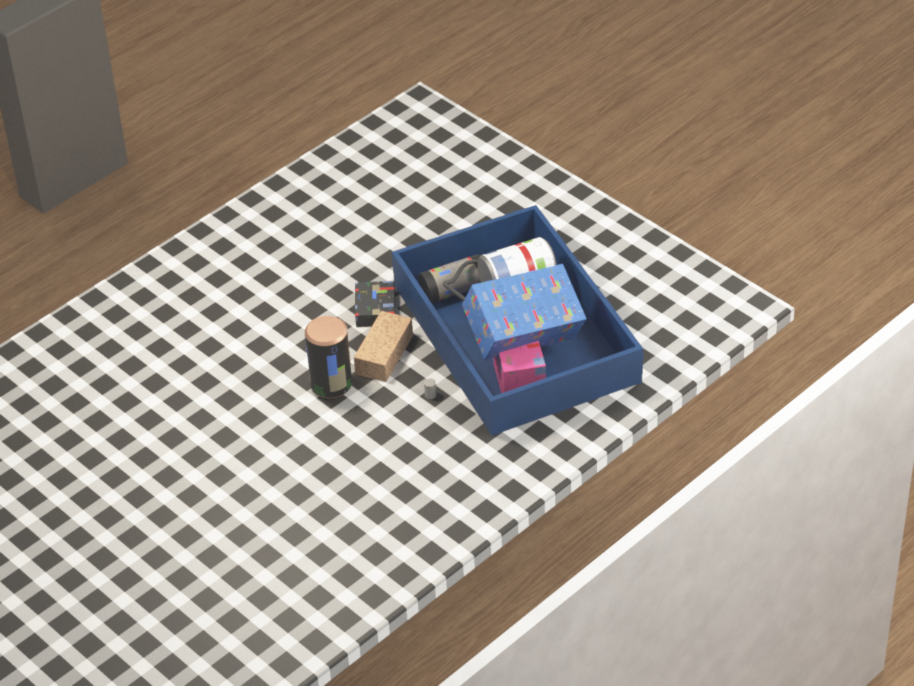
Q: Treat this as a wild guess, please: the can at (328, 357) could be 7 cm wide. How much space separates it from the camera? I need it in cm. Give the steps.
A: Real span ≈ 6.4 cm
Edge pixels: (307, 359), (349, 355)
Span in the image = √((349 − 307)² + (359 − 355)²) = 42 px
Focal length ≈ 2340 px
Depth = focal length × real span ÷ span in the image = 2340 × 6.4 ÷ 42 = 356.6 cm
